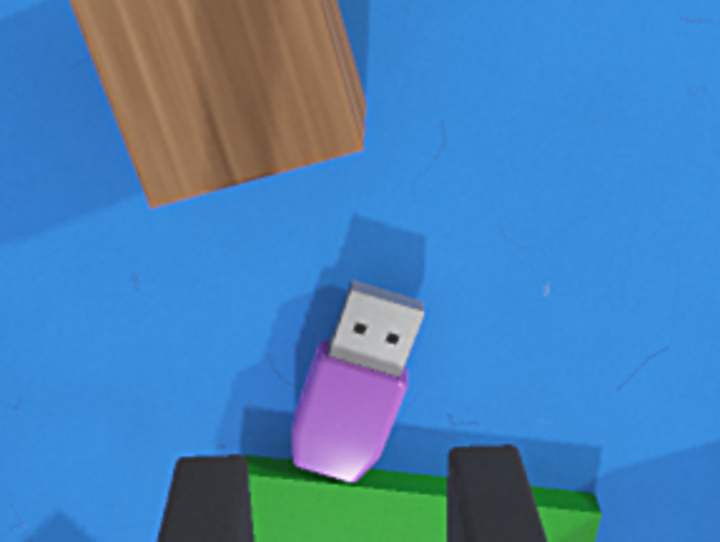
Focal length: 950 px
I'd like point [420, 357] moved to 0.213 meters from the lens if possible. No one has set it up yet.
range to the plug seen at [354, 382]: 0.148 meters.
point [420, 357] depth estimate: 0.155 meters.
